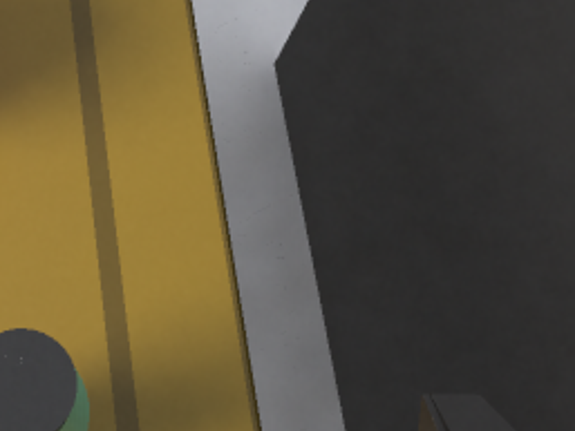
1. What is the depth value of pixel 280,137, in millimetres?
1349 mm
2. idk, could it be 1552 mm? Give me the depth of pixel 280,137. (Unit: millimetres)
1349 mm
